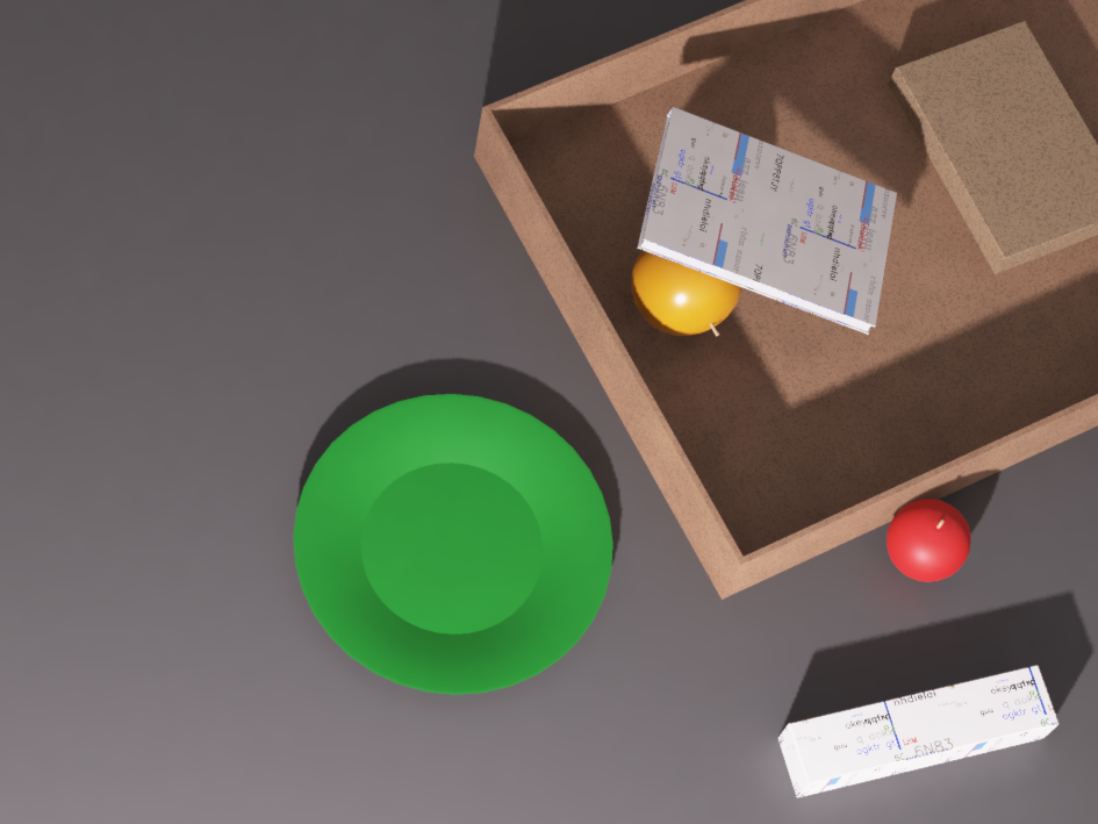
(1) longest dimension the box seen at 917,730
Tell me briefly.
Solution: It comes to about 0.6ft.
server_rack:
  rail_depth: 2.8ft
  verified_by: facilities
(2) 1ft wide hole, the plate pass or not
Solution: Yep
